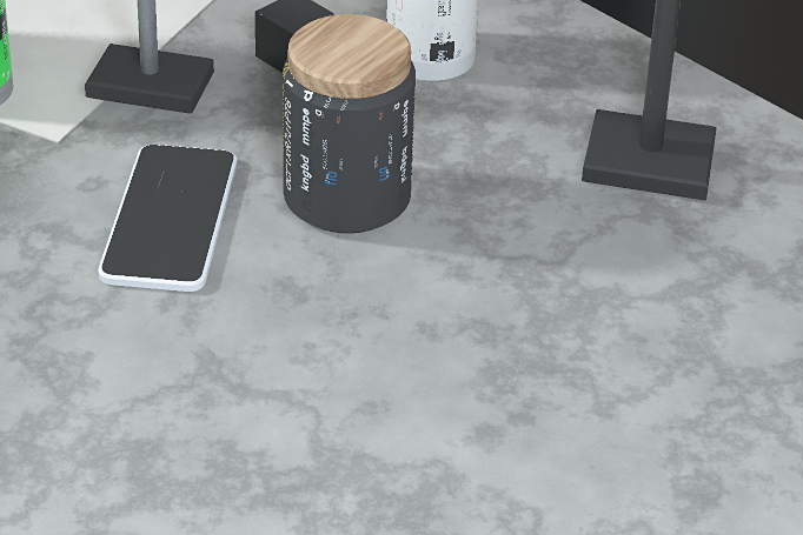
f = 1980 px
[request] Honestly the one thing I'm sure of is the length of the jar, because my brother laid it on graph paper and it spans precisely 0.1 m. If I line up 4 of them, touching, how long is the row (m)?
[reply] 0.4 m
